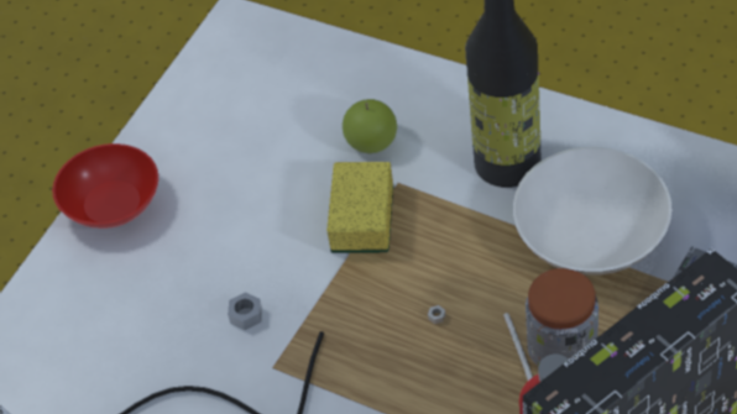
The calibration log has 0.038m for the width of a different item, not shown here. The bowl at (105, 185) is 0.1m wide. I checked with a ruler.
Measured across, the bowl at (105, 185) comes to 0.1m.
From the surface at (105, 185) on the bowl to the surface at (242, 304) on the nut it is 0.2m.
